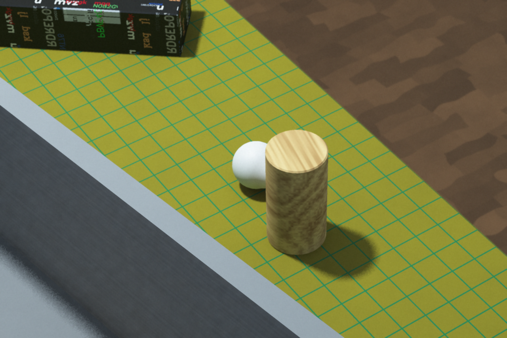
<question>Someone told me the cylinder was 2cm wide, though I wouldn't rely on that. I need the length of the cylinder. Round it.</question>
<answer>approx. 7cm</answer>
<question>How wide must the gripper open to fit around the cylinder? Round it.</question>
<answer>approx. 3cm</answer>
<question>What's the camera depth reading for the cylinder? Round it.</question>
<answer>approx. 71cm</answer>
